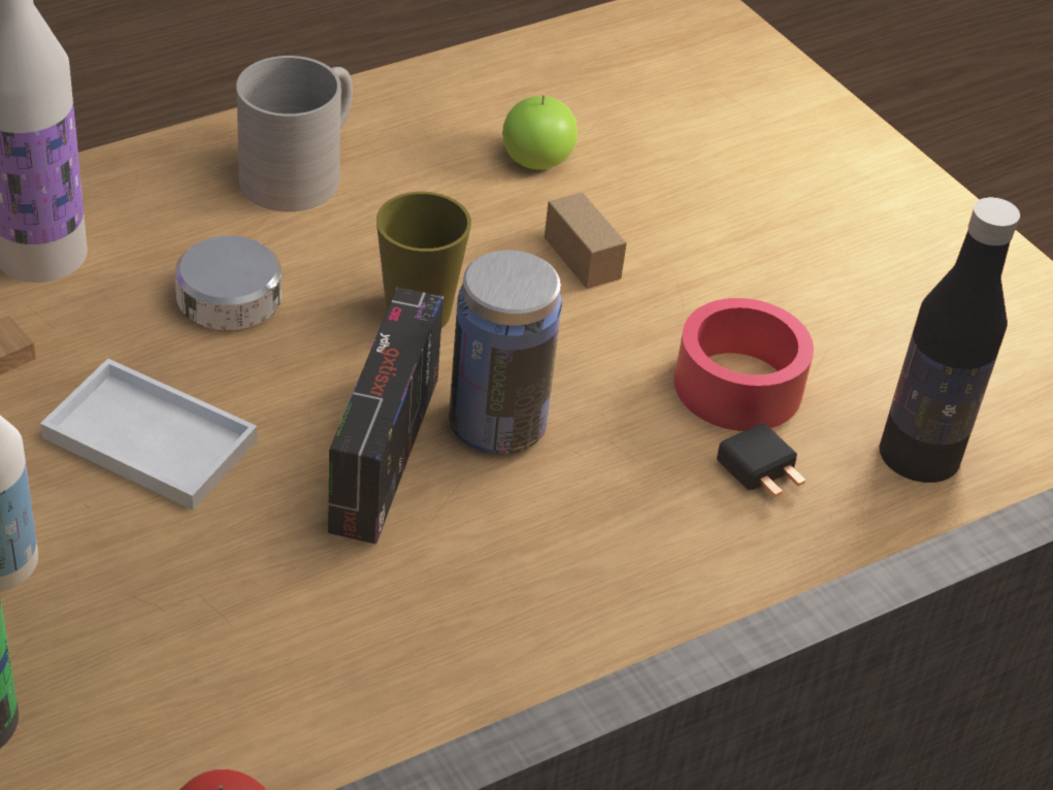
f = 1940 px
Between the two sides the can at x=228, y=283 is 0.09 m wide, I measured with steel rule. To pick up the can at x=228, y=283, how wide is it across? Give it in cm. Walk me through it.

Physical size = 9.0 cm (given)
There's nothing to calculate: the width is 9.0 cm.
